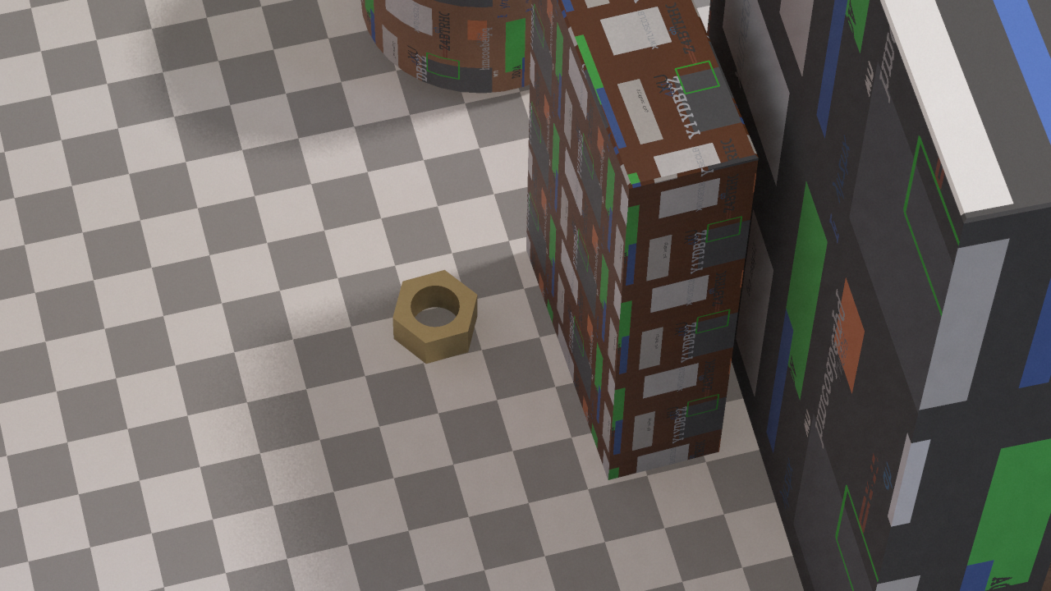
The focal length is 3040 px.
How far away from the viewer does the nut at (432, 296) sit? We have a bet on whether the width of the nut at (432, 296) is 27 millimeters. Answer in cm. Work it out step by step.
Physical span ≈ 2.7 cm
Endpoints: (395, 306), (474, 327)
Span in the image = √((474 - 395)² + (327 - 306)²) = 82 px
Distance from the camera = focal length × physical span / span in the image = 3040 × 2.7 / 82 = 100.1 cm
